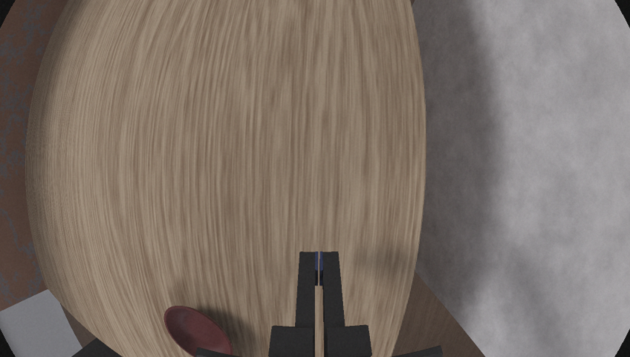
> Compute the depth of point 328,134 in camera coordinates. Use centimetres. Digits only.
16.5
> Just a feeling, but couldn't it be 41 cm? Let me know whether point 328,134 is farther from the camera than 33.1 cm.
Nope
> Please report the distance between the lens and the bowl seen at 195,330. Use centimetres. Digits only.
17.8
